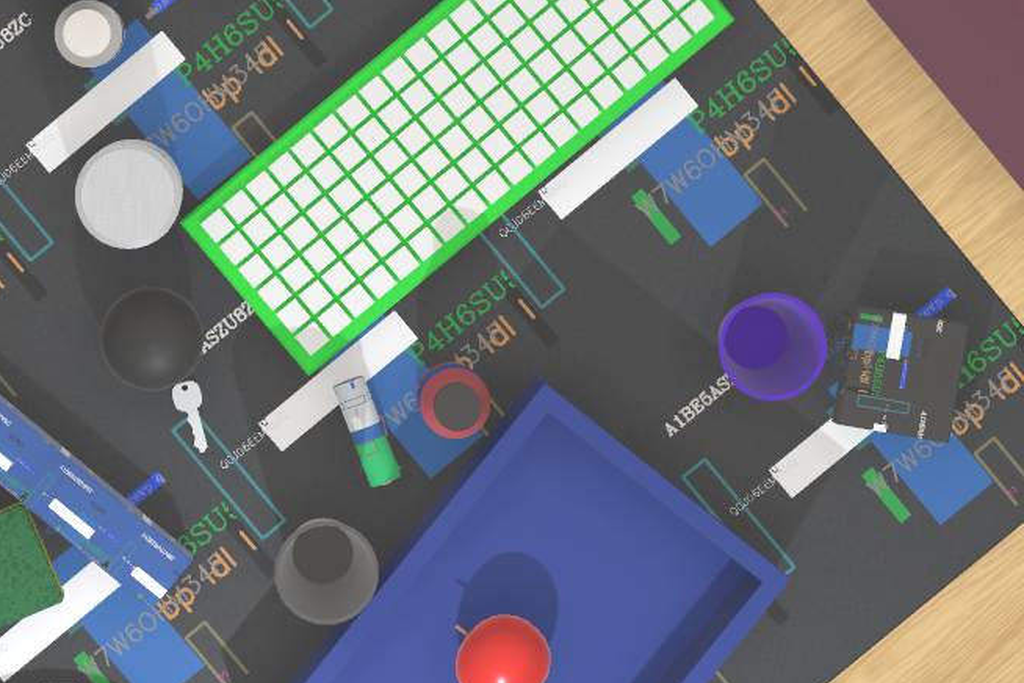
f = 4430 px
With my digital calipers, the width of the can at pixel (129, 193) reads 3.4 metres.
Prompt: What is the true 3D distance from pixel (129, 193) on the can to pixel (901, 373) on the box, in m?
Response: 0.52 metres

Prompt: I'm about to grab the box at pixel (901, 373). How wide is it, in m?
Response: 0.08 metres

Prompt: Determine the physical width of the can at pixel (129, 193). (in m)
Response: 3.4 metres can't be right. It looks like about 0.07 metres.

